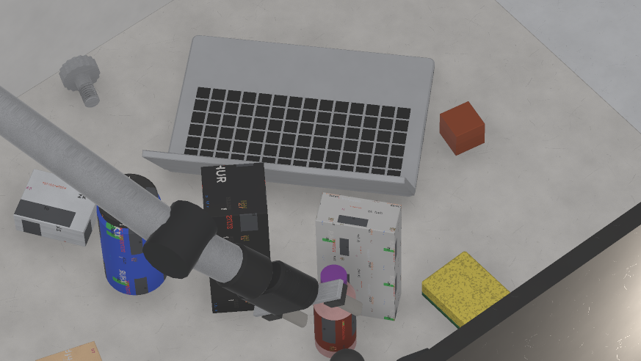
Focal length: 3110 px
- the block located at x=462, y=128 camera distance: 3.7 metres.
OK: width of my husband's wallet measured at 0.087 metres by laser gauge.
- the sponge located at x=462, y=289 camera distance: 3.6 metres.
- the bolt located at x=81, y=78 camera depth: 3.8 metres.
